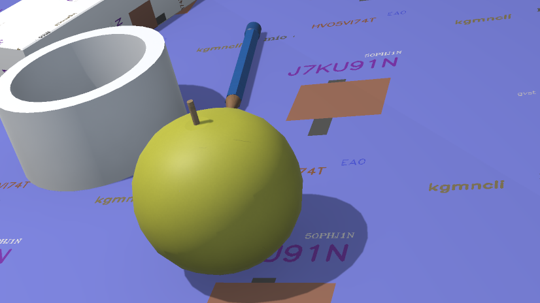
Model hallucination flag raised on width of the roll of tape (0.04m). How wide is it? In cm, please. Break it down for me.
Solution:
Distance ≈ 45.0 cm
Edges: (8, 137), (176, 81)
Span in pixels = √((176 - 8)² + (137 - 81)²) = 177 px
Focal length ≈ 860 px
Real span = distance · span in pixels / focal length = 45.0 · 177 / 860 = 9.3 cm
